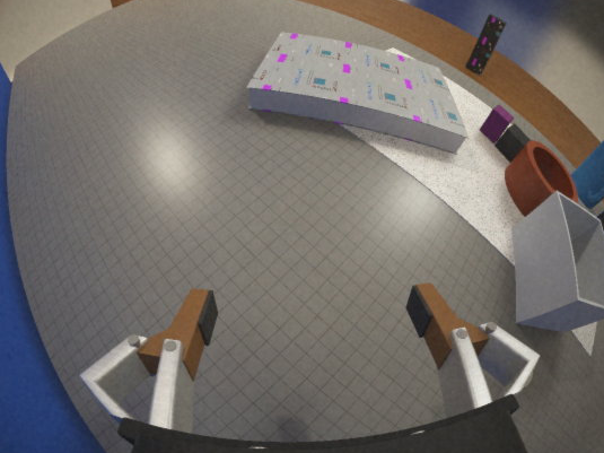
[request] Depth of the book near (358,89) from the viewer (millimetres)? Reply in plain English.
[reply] 252 millimeters, roughly.
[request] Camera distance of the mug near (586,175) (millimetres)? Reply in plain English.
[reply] About 248 millimeters.
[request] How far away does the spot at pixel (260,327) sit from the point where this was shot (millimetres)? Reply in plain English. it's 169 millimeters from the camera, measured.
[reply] It's 169 millimeters away.
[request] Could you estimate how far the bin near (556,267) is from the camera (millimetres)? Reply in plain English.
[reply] It's 149 millimeters away.
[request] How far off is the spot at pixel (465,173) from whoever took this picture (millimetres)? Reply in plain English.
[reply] The depth is 254 millimeters.
